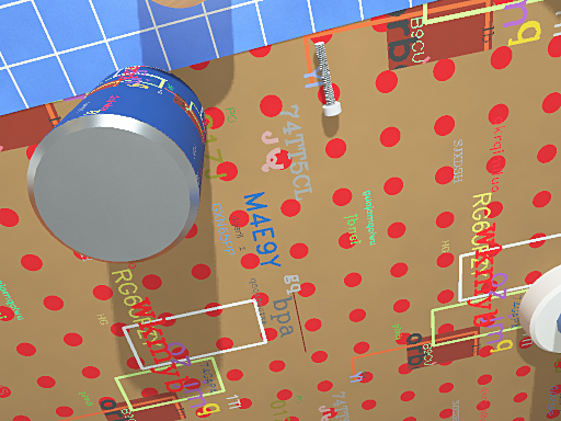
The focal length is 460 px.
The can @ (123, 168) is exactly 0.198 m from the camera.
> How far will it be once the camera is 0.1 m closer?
0.098 m
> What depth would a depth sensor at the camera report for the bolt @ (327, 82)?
0.293 m
